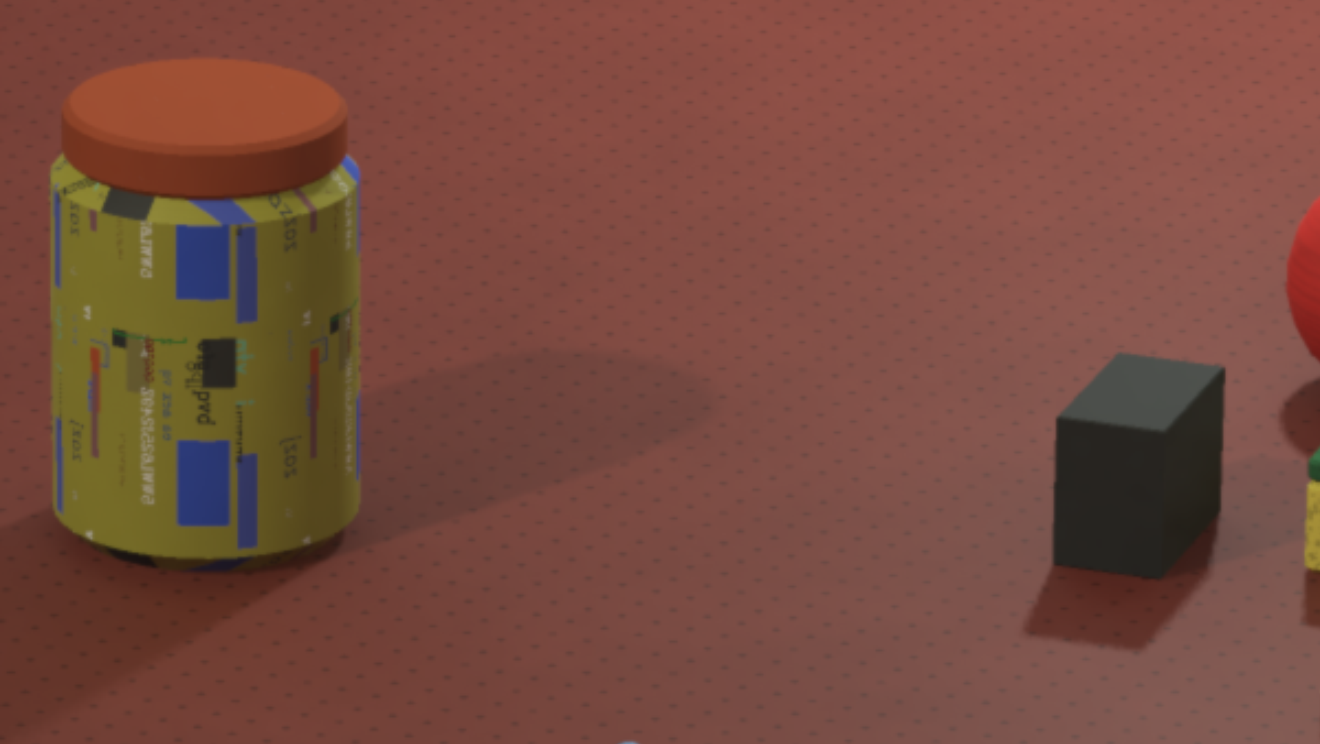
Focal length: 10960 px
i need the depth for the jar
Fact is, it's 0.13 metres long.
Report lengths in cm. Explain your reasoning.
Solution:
Actual size ~ 13.0 cm, as given
Edge pixels: (205, 60), (205, 571)
Size in the image = 571 - 60 = 511 px
Distance from the camera = focal length * actual size / size in the image = 10960 * 13.0 / 511 = 278.8 cm
